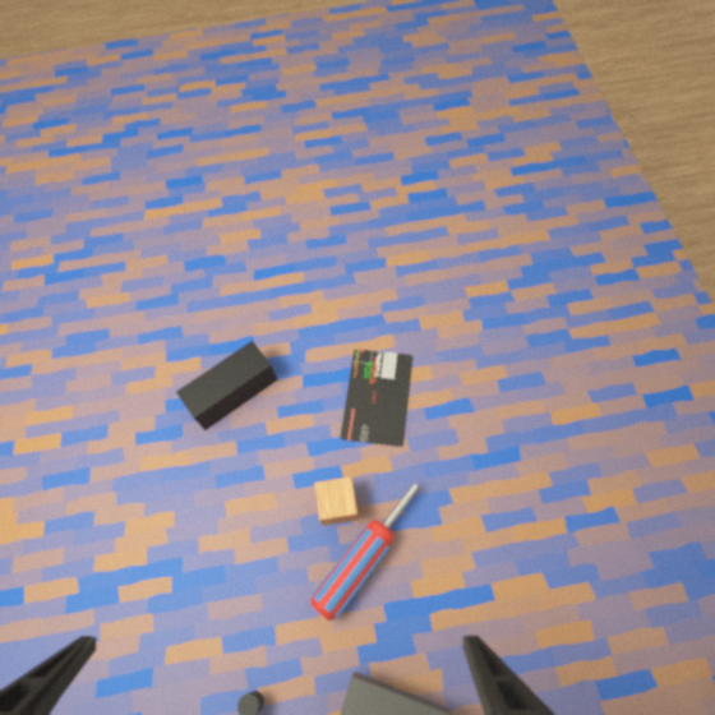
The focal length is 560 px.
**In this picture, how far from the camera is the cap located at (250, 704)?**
Approx. 37.9 centimetres

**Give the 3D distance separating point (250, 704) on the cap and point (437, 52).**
Approx. 69.1 centimetres

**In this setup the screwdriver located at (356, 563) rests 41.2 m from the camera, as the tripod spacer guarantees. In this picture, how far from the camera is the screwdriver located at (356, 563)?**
It looks closer to 41.2 centimetres, so I'd double-check that 41.2 m.

